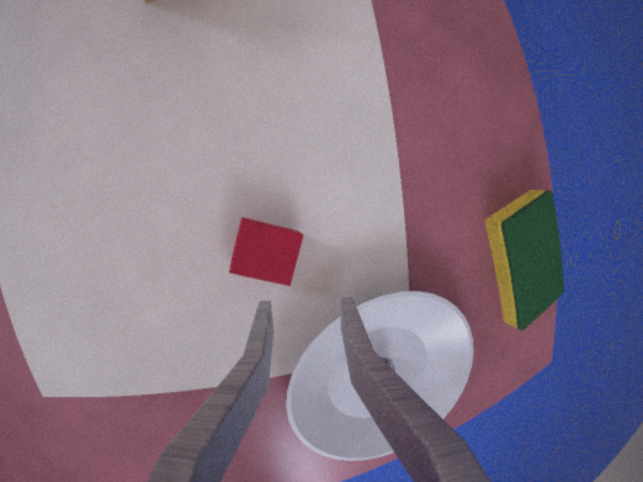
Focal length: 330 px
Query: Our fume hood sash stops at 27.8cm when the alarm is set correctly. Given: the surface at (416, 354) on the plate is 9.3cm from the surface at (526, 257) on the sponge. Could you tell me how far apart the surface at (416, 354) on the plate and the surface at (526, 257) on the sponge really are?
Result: It comes to 9.3cm.
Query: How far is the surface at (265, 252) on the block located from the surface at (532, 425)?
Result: 166.1cm
